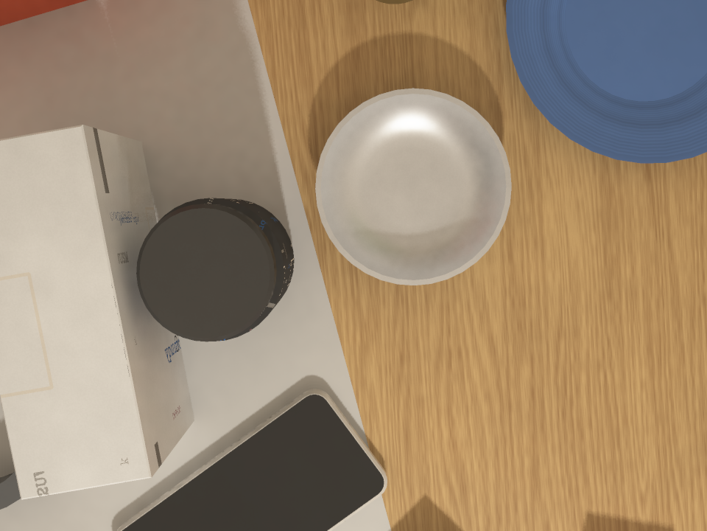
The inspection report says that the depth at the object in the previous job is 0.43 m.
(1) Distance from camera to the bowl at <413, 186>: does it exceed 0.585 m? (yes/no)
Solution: No
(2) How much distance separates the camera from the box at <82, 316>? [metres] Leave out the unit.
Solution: 0.388
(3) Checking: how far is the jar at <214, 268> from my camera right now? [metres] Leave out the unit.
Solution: 0.396
